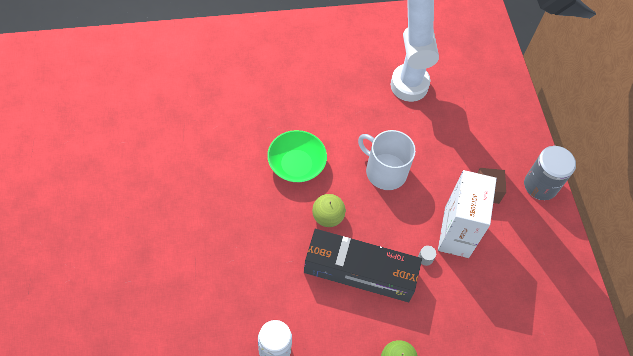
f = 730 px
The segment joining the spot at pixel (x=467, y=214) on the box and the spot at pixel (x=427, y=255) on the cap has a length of 0.15 m.
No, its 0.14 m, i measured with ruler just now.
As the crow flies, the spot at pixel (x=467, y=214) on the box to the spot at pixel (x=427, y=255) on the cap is 0.14 m.
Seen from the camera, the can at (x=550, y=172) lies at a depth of 1.39 m.
